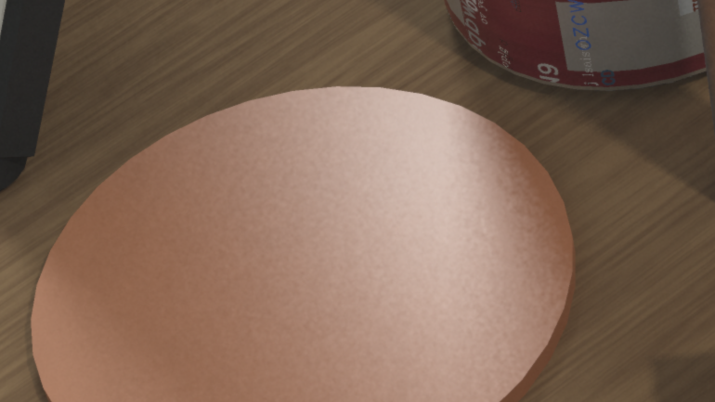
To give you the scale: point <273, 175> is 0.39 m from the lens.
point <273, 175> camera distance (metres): 0.39
